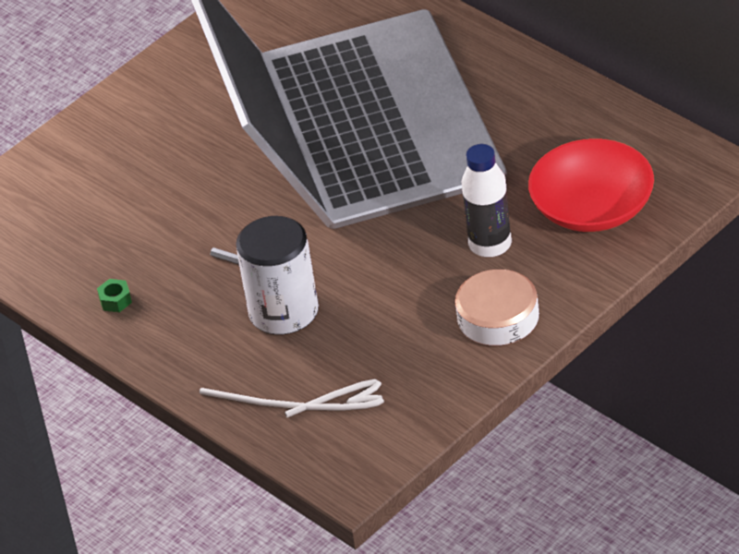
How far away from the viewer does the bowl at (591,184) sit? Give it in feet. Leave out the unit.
11.8

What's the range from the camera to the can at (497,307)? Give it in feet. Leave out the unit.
11.3

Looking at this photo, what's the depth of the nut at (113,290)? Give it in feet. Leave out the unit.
11.7

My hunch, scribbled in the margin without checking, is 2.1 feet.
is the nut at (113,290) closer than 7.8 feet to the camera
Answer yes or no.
No.

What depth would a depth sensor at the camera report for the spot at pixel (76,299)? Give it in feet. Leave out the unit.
11.7

